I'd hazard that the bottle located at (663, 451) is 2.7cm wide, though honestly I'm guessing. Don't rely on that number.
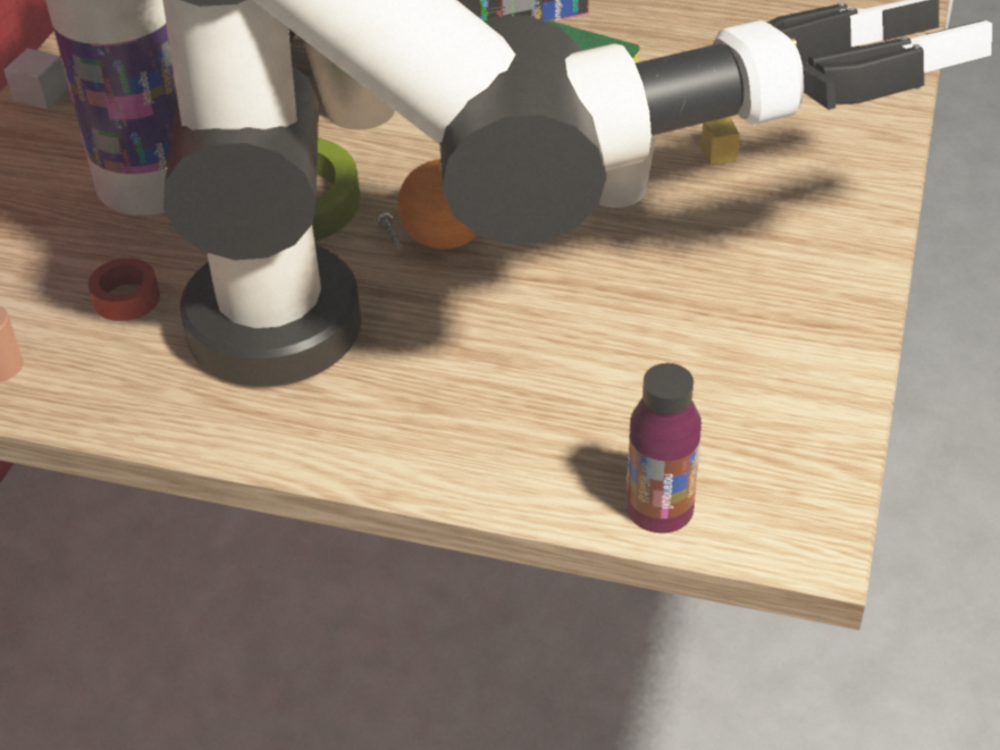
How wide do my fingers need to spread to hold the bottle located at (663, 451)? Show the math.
Distance ≈ 95.0 cm
Opposite edges: (629, 446), (698, 449)
Span in pixels = √((698 - 629)² + (449 - 446)²) = 69 px
Focal length ≈ 1580 px
Physical span = distance × span in pixels / focal length = 95.0 × 69 / 1580 = 4.1 cm
